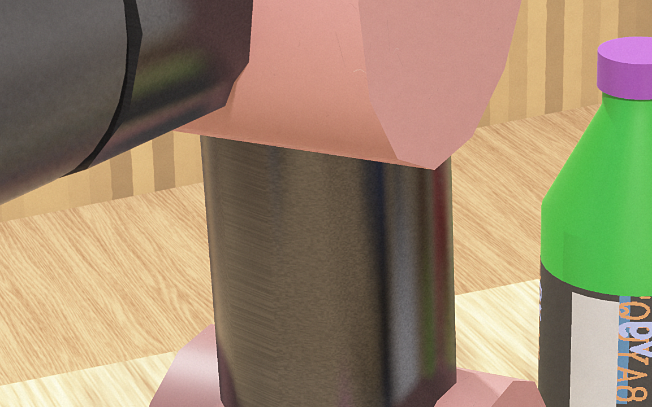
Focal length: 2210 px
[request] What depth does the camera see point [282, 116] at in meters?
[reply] 0.4
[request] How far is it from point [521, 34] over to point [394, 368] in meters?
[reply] 2.868
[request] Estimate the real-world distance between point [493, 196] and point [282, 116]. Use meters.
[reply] 2.798
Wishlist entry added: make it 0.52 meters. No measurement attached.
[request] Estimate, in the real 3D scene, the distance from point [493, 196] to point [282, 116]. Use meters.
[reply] 2.798
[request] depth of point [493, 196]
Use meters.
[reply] 3.186
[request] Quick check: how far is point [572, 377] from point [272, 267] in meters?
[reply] 0.257
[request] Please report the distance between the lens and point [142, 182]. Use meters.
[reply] 3.216
